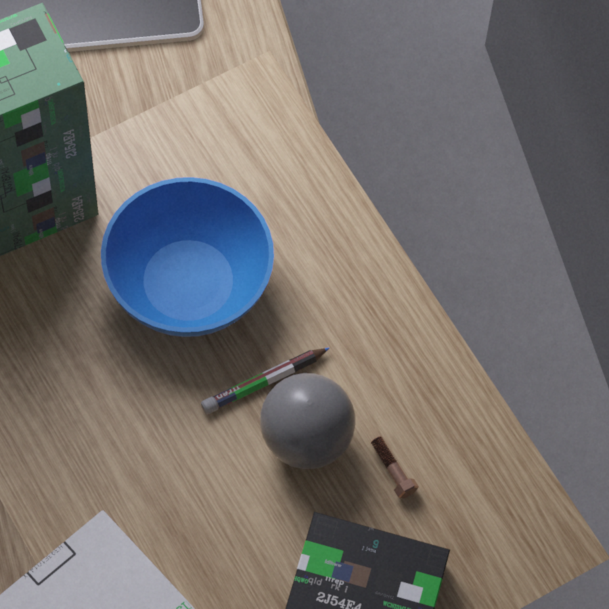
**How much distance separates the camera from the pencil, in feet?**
~4.6ft.

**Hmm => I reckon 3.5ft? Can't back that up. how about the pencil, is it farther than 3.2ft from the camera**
Yep.

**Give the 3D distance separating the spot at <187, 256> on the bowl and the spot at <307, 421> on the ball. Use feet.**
~0.5ft.

